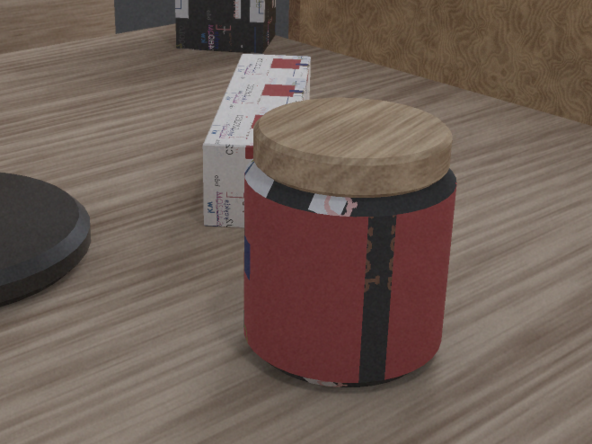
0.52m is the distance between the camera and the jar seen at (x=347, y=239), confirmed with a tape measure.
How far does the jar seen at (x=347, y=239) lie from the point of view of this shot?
0.52m
